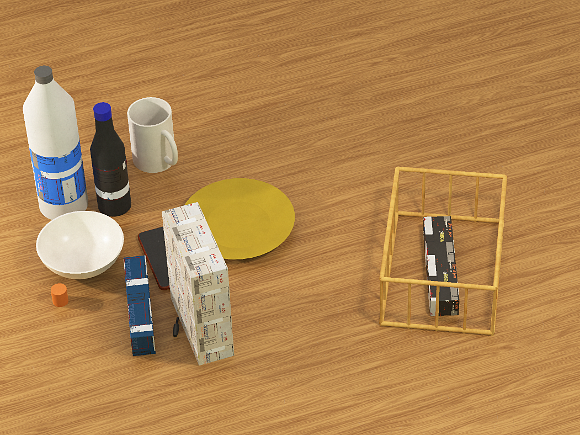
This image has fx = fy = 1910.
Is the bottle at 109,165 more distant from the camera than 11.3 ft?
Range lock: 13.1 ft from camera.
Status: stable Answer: yes
